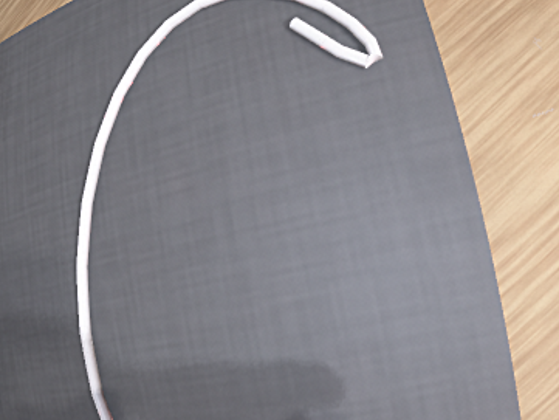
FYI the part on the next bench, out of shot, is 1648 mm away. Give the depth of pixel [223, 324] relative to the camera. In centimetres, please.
19.7 centimeters
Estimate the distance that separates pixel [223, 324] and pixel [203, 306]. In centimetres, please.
1.2 centimeters
